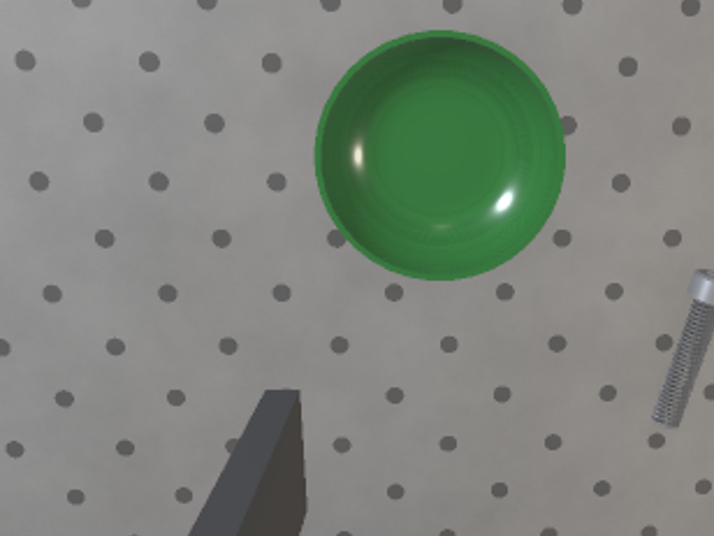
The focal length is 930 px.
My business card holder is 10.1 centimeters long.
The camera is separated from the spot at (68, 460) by 52 centimeters.
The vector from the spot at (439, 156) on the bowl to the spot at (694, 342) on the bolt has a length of 16.3 centimeters.
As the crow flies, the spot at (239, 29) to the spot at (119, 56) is 5.9 centimeters.
